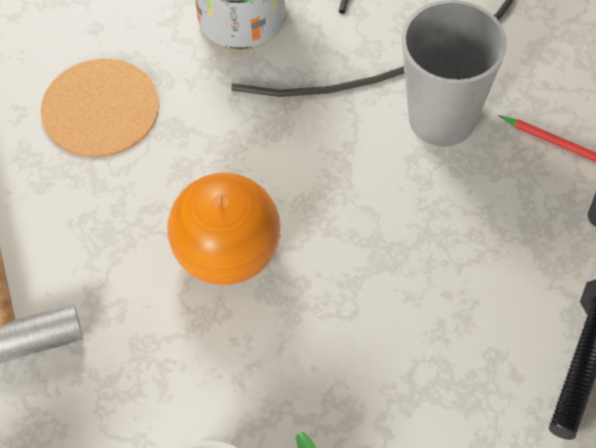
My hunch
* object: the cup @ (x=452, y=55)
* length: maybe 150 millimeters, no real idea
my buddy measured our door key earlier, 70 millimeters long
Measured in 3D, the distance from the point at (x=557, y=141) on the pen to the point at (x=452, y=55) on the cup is 107 millimeters.
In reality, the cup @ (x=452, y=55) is 68 millimeters wide.
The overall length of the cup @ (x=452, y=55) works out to 113 millimeters.
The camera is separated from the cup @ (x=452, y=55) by 959 millimeters.
